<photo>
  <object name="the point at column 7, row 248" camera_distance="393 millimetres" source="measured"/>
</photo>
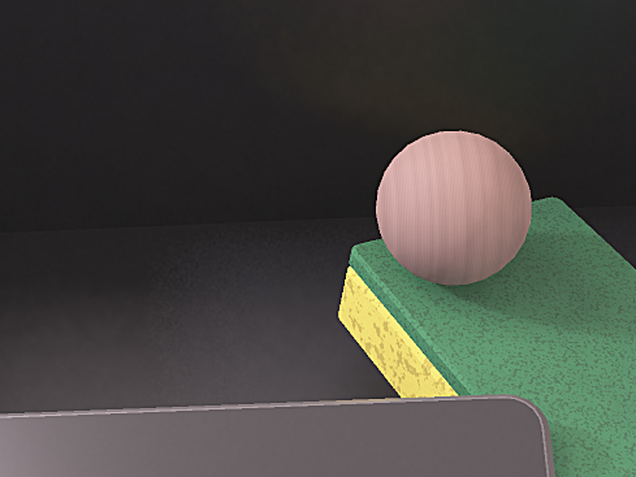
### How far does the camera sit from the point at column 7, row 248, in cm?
39.3 centimetres from the camera.

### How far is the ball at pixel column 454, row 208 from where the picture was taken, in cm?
The camera is 29.5 centimetres from the ball at pixel column 454, row 208.

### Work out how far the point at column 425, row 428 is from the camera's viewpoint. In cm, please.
That's 27.7 centimetres.

